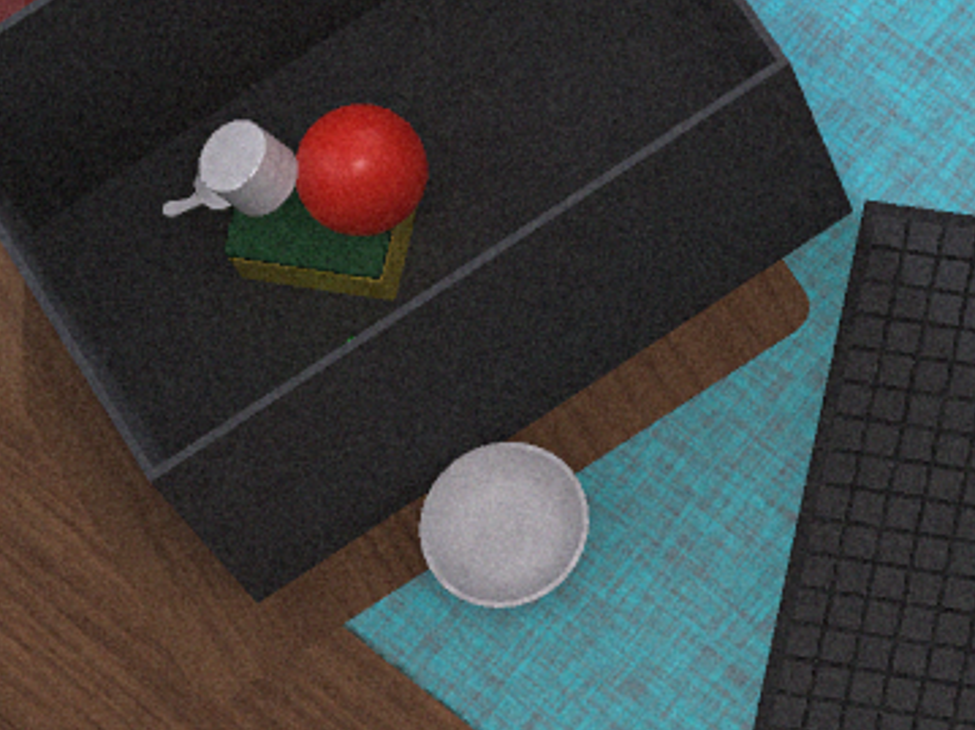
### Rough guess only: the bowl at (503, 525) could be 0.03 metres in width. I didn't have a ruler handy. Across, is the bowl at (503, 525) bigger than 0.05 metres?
yes

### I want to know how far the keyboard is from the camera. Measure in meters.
2.92

